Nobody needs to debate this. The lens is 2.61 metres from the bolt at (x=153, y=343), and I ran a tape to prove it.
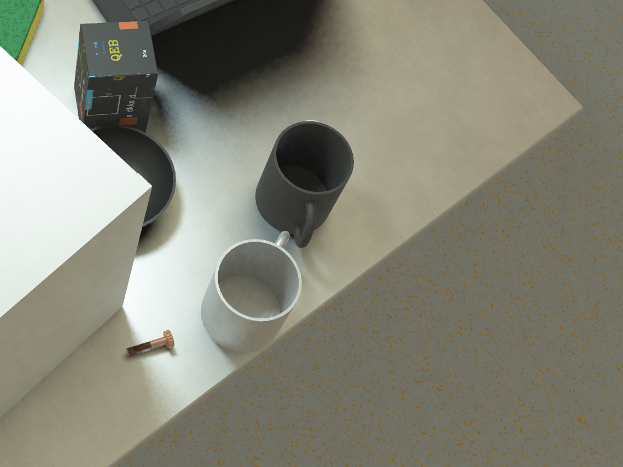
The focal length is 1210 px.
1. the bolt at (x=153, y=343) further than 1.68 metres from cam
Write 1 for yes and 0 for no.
1
